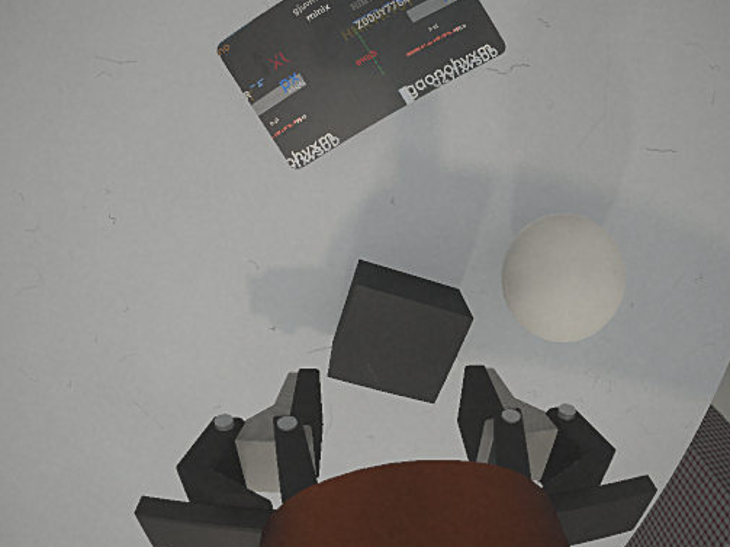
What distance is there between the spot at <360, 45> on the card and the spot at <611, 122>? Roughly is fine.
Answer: Roughly 10 cm.
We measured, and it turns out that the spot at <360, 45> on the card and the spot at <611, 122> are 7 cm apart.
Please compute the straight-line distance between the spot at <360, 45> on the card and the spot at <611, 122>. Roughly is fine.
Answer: 7 cm.
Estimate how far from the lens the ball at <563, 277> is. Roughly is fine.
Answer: Roughly 9 cm.
